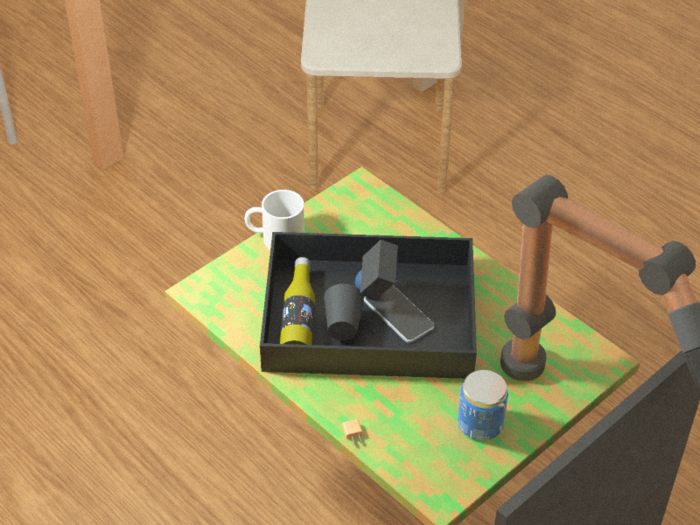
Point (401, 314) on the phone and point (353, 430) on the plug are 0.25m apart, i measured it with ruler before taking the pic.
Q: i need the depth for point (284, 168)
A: ~3.38m
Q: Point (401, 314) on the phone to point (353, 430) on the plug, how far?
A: 0.25m
